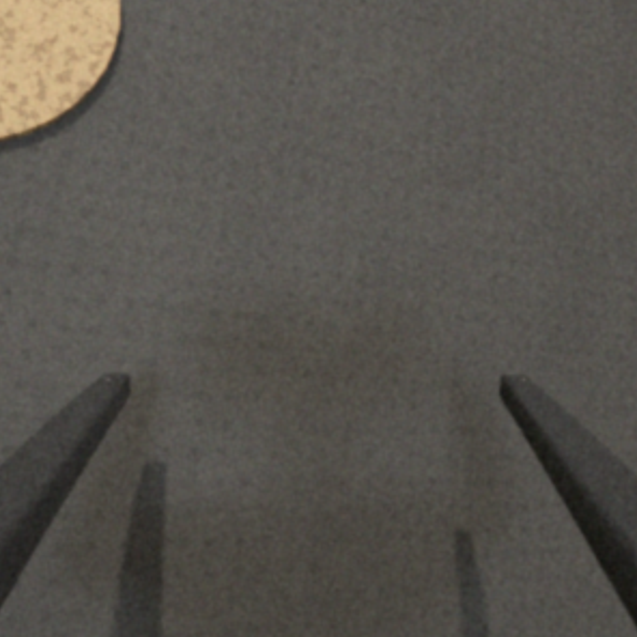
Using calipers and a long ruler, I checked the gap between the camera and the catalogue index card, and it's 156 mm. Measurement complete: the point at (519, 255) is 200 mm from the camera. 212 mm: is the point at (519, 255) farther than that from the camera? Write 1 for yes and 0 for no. 0
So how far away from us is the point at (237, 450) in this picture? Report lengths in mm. 162
